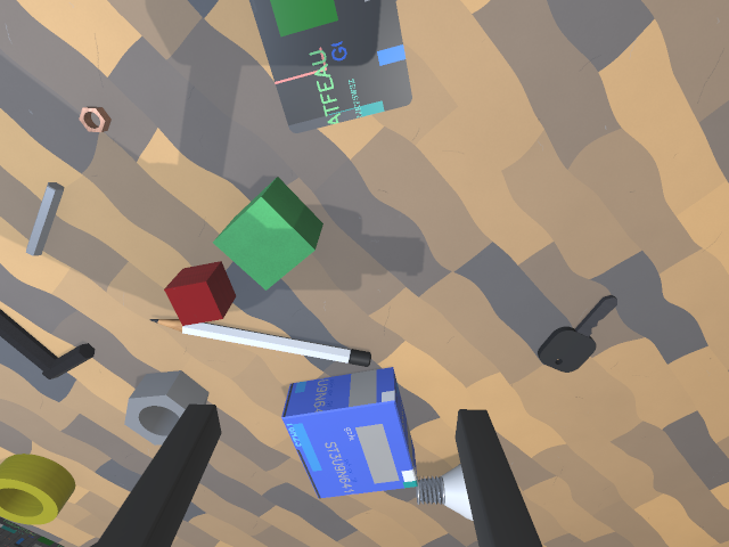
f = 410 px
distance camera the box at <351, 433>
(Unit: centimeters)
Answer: 22.7
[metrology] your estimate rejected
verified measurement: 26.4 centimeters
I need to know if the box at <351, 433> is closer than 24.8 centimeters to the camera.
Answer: nope
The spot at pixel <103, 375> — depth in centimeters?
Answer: 28.9
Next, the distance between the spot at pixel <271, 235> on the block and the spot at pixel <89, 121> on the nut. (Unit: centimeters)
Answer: 11
